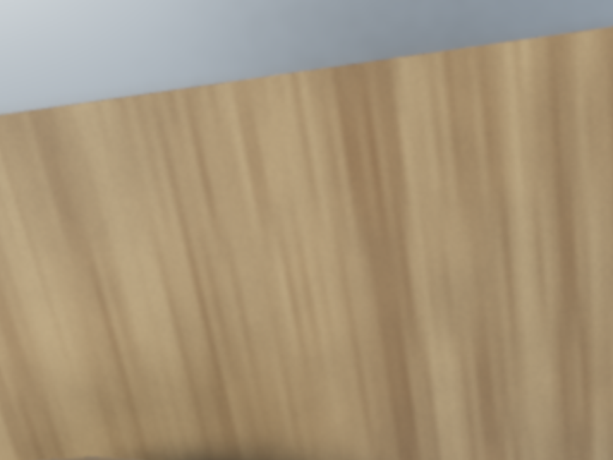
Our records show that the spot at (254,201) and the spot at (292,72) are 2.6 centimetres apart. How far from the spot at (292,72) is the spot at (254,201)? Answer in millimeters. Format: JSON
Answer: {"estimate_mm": 26}
